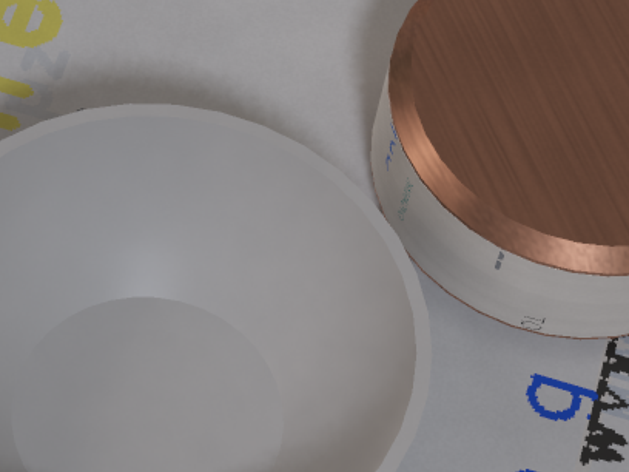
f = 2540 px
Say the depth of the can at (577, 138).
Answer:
522 mm.
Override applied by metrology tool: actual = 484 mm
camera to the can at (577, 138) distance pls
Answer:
484 mm.
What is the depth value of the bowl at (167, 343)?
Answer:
483 mm.
